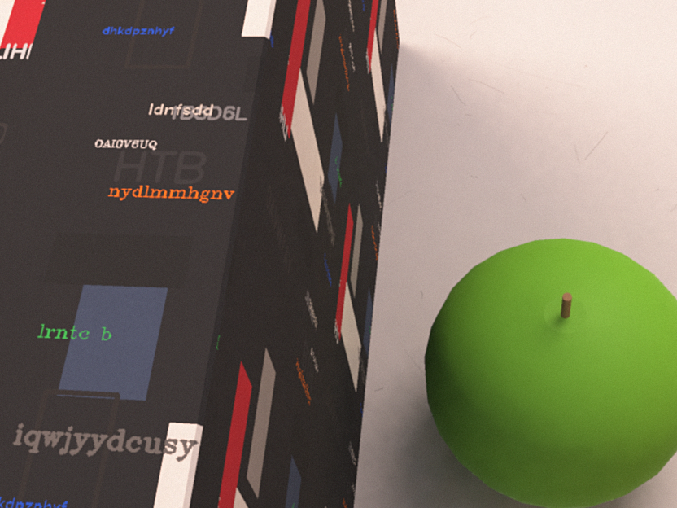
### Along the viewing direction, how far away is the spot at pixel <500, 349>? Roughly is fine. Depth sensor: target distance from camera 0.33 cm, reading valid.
It looks closer to 32 cm, so I'd double-check that 0.33 cm.

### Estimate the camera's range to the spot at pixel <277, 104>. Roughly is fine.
~24 cm.

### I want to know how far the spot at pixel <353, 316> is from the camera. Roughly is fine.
~36 cm.

